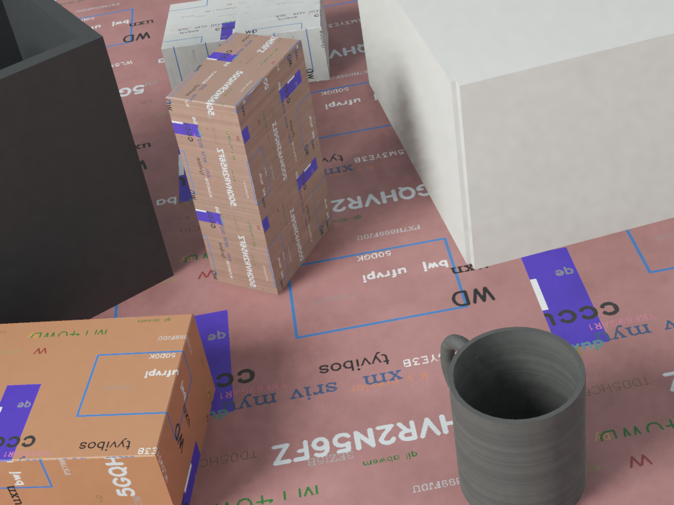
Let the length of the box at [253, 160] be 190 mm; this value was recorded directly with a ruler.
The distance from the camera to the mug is 693 mm.
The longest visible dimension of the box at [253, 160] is 190 mm.
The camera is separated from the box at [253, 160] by 784 mm.
